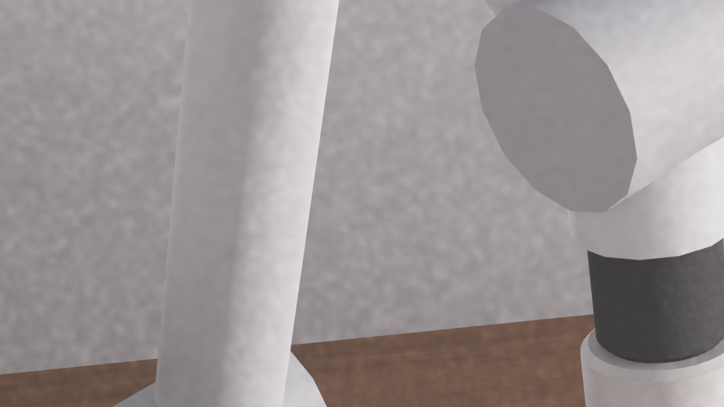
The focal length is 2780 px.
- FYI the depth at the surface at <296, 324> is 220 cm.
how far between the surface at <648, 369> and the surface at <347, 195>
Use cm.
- The segment joining the surface at <648, 369> and the surface at <347, 195> has a length of 79.3 cm.
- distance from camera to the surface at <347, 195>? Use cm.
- The surface at <347, 195> has a depth from the camera of 213.1 cm.
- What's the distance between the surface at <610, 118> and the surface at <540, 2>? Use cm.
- Between the surface at <610, 118> and the surface at <540, 2>, the distance is 6.4 cm.
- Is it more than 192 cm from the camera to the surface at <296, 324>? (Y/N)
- Y.
